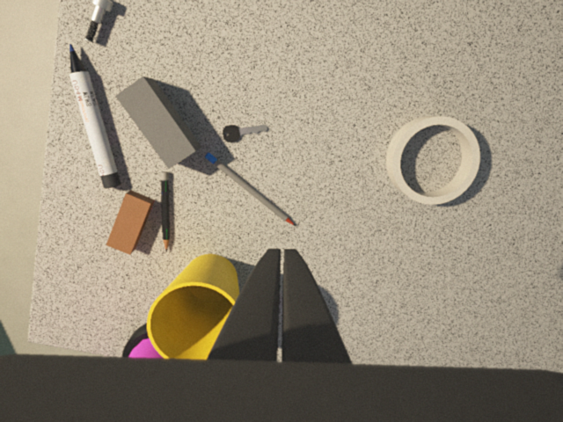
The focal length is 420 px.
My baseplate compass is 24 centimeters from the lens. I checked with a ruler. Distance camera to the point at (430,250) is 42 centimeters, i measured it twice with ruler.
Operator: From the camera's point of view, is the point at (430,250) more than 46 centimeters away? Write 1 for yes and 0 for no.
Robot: 0
